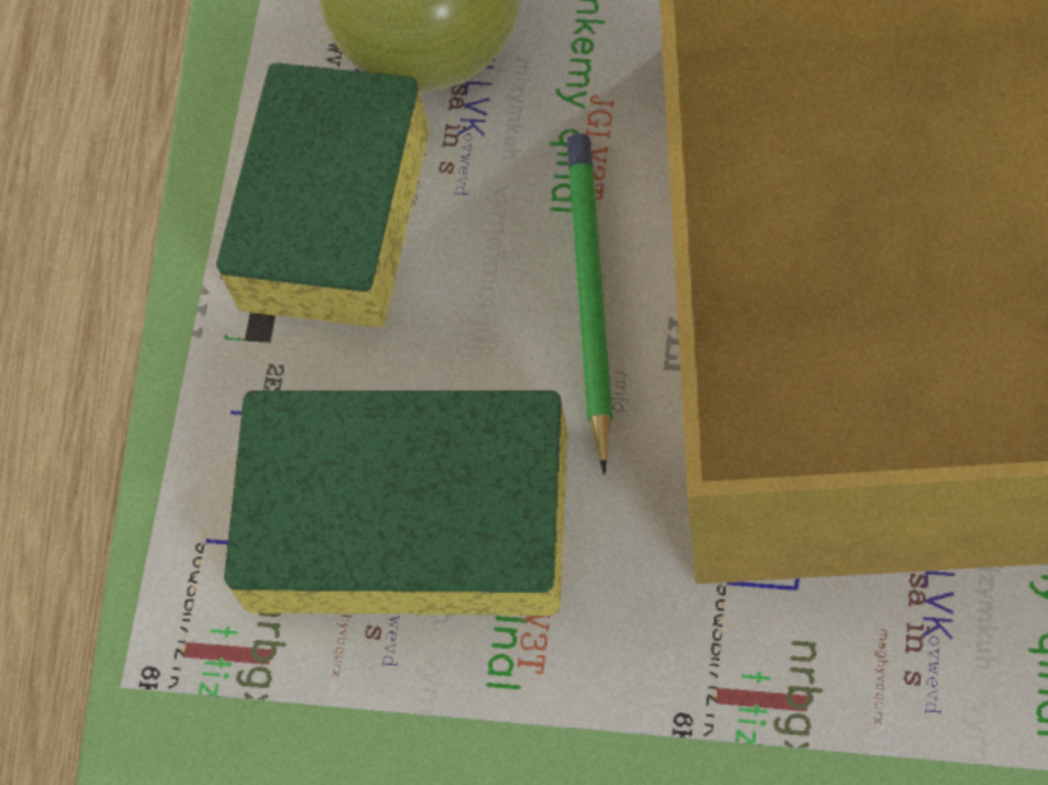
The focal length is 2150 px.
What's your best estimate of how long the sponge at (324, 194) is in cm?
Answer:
9.6
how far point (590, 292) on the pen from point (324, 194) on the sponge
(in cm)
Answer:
10.5
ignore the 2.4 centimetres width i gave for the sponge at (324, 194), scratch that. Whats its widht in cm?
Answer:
6.5
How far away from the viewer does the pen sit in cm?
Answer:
80.5
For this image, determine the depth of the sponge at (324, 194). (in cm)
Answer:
79.9
